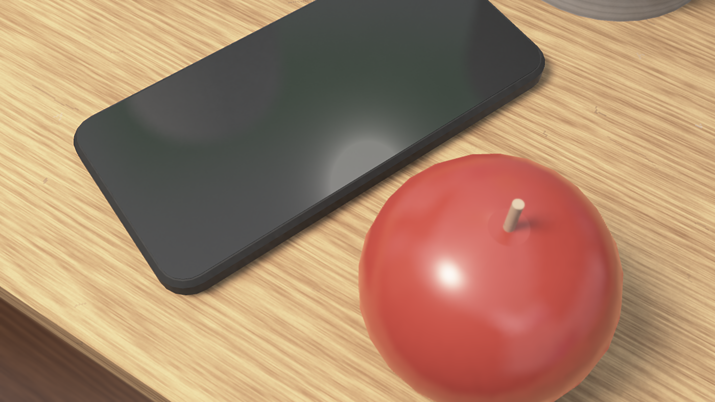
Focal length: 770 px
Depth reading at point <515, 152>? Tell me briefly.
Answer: 246 millimetres or so.
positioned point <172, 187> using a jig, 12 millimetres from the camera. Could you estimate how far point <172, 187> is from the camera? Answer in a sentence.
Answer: It looks closer to 228 millimetres, so I'd double-check that 12 millimetres.
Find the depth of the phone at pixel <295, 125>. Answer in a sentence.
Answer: The depth is 239 millimetres.
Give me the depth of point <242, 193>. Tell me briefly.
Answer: About 227 millimetres from the camera.
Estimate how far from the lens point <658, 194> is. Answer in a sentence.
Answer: I'd say 239 millimetres.
